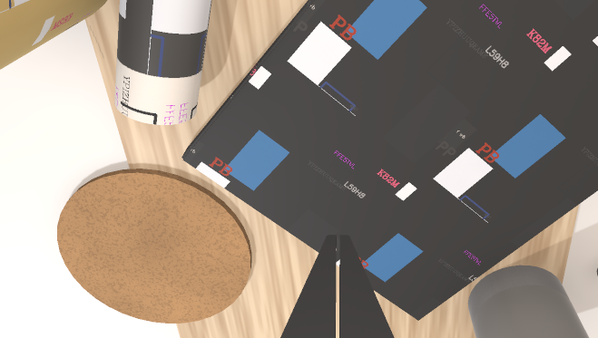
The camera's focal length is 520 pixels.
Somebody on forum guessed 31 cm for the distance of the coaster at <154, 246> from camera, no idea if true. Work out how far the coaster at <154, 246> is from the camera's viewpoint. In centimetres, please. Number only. 28
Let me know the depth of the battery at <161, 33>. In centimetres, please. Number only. 19
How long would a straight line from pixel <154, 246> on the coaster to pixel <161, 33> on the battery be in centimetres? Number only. 13
